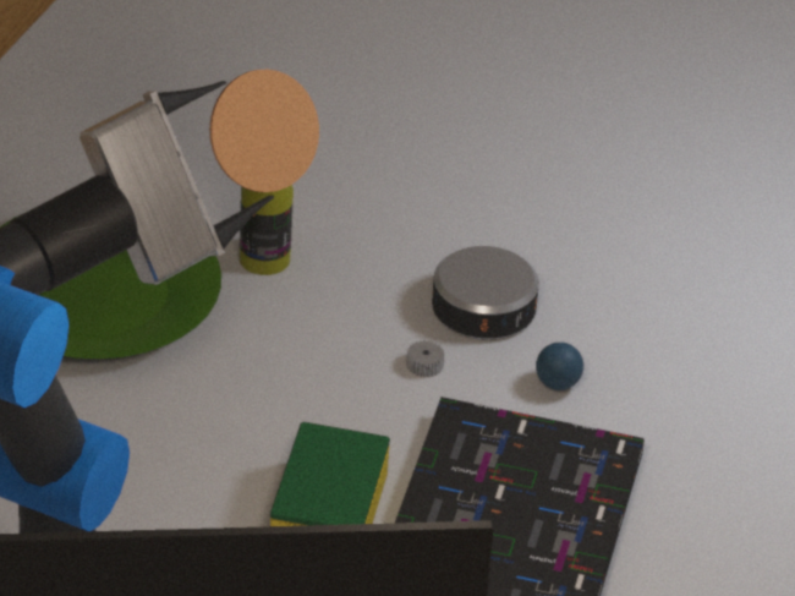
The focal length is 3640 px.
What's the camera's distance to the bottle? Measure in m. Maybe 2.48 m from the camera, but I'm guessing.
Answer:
About 2.94 m.
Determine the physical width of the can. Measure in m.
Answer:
About 0.08 m.
